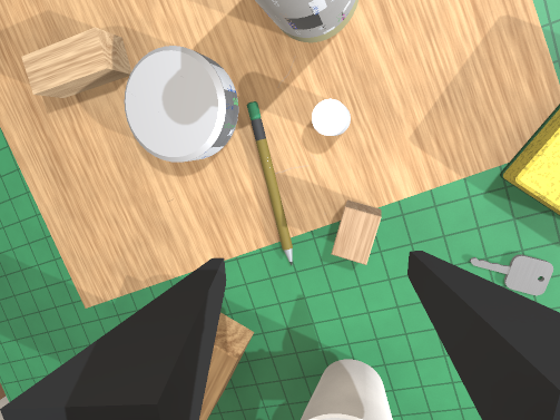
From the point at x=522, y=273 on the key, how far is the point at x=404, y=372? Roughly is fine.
5 inches
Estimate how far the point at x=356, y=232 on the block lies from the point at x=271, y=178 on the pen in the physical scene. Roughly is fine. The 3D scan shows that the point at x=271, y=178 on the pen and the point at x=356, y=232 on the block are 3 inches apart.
3 inches
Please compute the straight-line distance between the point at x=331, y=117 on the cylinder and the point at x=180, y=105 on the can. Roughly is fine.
4 inches
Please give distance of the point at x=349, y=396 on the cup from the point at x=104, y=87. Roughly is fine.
12 inches
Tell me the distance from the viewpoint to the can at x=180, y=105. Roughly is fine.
10 inches
